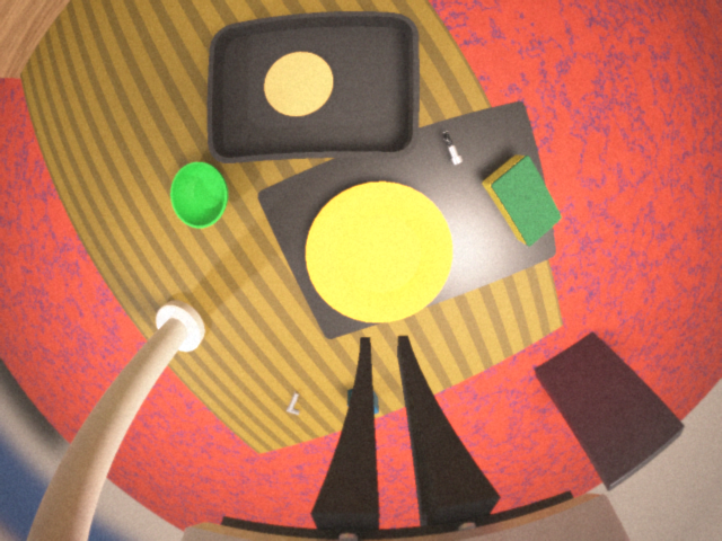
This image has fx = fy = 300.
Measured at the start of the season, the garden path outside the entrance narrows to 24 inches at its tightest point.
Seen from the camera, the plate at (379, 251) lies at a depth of 16.1 inches.
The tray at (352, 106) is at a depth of 13.4 inches.
